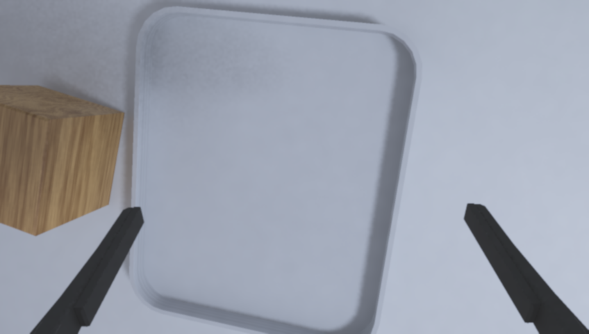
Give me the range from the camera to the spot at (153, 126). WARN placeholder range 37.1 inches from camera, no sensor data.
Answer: 8.5 inches
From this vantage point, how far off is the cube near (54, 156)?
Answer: 7 inches
